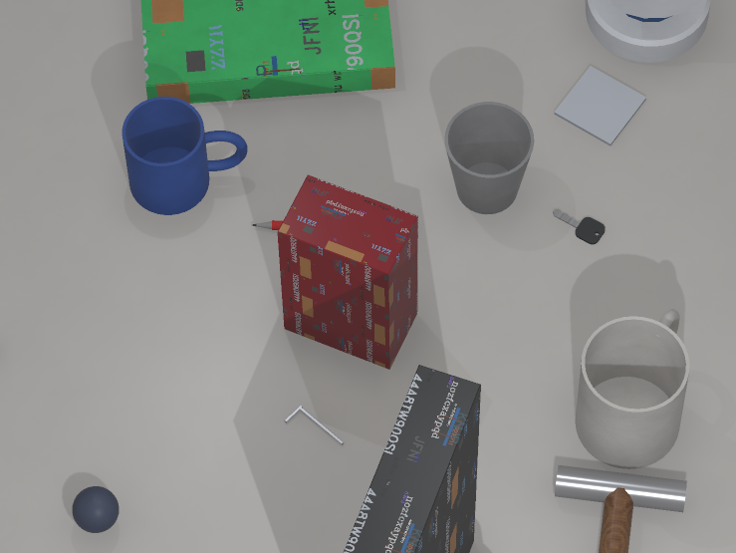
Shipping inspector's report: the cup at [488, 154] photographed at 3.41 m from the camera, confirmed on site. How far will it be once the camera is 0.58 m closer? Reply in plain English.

That comes to 2.83 m.

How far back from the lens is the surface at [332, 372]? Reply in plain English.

The surface at [332, 372] is at a depth of 3.3 m.

